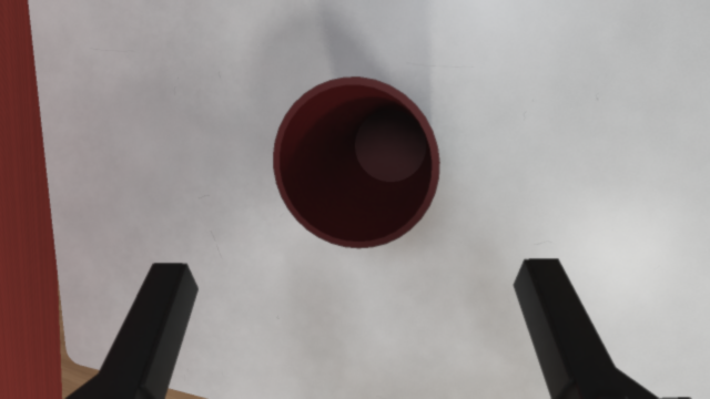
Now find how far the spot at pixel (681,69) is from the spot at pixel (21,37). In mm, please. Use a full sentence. Between the spot at pixel (21,37) and the spot at pixel (681,69), the distance is 673 mm.
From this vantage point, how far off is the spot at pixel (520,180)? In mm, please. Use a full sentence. The spot at pixel (520,180) is at a depth of 239 mm.
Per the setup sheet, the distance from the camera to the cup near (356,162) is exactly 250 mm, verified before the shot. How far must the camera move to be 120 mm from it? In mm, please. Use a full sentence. Going by the figure you gave, it's 130 mm.
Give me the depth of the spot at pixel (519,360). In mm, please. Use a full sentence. The depth of the spot at pixel (519,360) is 258 mm.
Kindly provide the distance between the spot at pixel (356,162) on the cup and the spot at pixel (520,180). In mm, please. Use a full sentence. The direct distance between the spot at pixel (356,162) on the cup and the spot at pixel (520,180) works out to 94 mm.
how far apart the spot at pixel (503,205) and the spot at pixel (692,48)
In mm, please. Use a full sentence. The direct distance between the spot at pixel (503,205) and the spot at pixel (692,48) works out to 116 mm.
